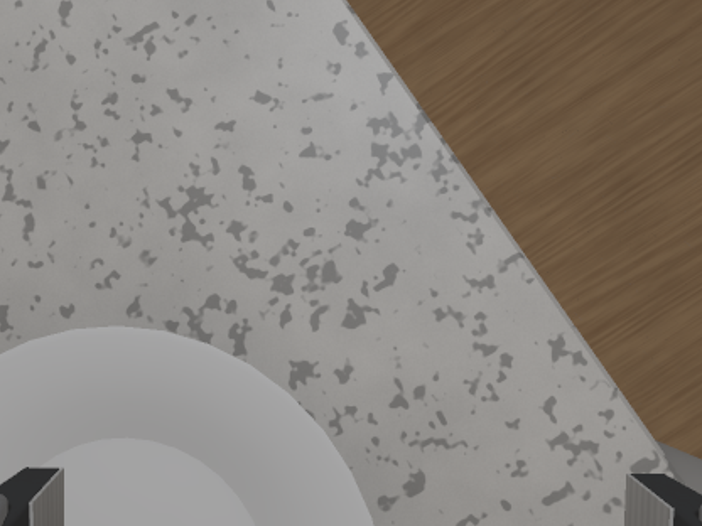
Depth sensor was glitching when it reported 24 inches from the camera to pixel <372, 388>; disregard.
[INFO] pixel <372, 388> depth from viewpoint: 10 inches
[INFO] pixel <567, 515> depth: 10 inches
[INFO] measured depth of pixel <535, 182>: 38 inches
